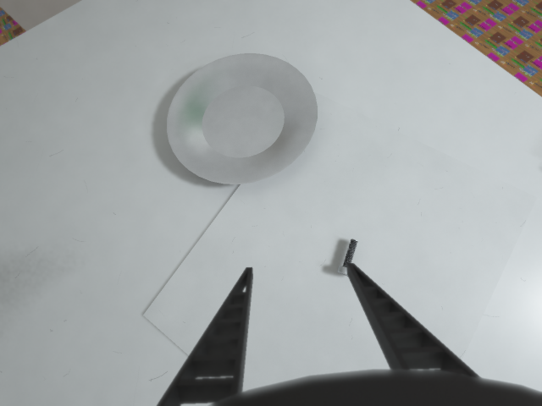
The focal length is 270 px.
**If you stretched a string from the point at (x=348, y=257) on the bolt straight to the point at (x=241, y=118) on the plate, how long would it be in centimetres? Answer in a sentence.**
The 3D distance between the point at (x=348, y=257) on the bolt and the point at (x=241, y=118) on the plate comes to 21.9 centimetres.

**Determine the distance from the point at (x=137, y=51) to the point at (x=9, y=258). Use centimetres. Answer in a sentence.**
A straight line from the point at (x=137, y=51) to the point at (x=9, y=258) would be 33.8 centimetres long.

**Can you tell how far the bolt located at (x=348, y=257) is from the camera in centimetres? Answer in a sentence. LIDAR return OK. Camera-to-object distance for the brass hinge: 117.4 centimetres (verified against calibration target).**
The camera sees the bolt located at (x=348, y=257) at a depth of 28.1 centimetres.

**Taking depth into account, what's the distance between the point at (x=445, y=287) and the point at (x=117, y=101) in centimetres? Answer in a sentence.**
The Euclidean distance from the point at (x=445, y=287) to the point at (x=117, y=101) measures 48 centimetres.

